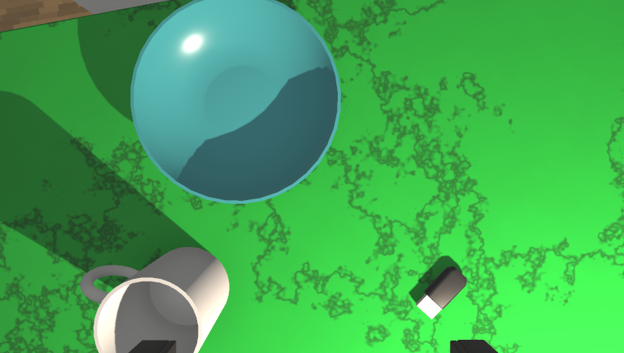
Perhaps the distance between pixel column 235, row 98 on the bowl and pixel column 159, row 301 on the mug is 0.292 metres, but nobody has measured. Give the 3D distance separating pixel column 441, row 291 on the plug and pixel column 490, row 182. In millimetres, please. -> About 125 mm
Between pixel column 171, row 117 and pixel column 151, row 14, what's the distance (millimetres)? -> About 111 mm
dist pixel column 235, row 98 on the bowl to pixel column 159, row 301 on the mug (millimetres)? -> About 227 mm
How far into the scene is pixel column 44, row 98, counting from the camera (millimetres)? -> About 435 mm
